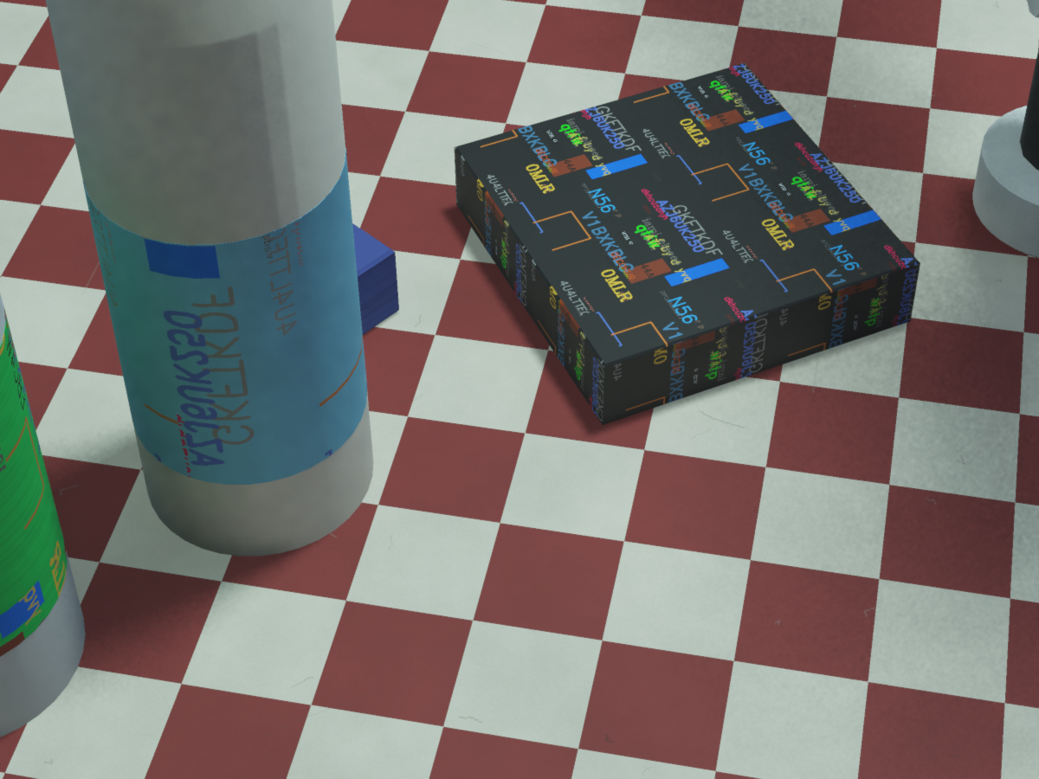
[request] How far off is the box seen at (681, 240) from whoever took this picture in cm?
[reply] 85
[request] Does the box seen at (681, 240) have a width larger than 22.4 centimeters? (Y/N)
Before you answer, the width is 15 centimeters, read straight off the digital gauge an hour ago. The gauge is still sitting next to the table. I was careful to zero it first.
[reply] N
